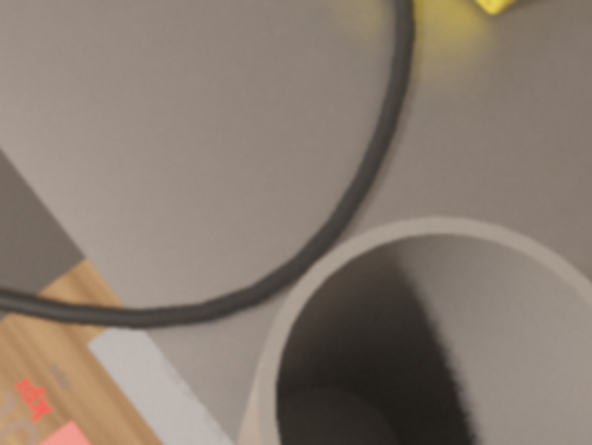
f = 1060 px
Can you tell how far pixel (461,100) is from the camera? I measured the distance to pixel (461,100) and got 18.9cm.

18.9cm.

